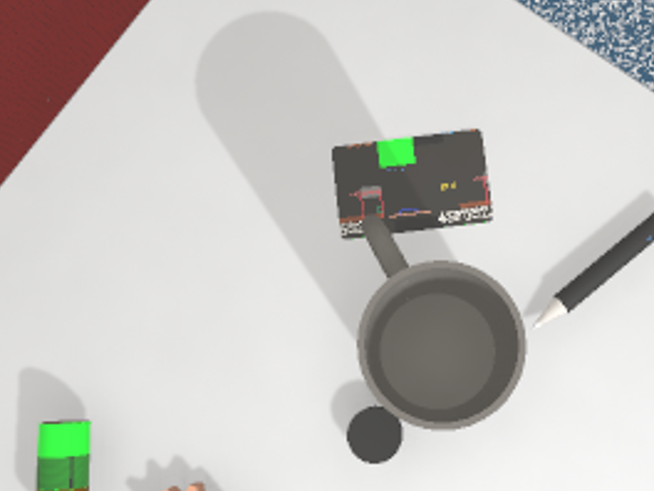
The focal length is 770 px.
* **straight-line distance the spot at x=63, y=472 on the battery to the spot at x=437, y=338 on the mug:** 0.21 meters
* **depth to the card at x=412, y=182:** 0.43 meters
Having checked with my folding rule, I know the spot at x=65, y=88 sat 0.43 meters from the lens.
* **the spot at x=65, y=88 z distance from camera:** 0.43 meters
